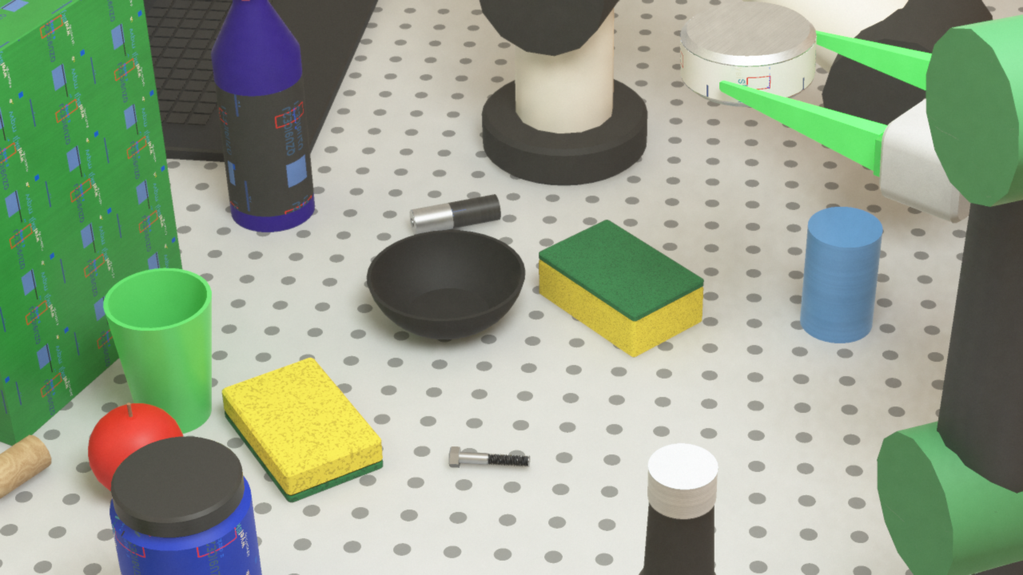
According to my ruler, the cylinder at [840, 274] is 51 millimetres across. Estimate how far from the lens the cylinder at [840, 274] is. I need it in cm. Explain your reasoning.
True size = 5.1 cm (given)
Edges: (804, 271), (877, 278)
Size in the image = sqrt((877 - 804)**2 + (278 - 271)**2) = 73 px
Focal length ~ 1920 px
Distance = focal length * true size / size in the image = 1920 * 5.1 / 73 = 134.1 cm
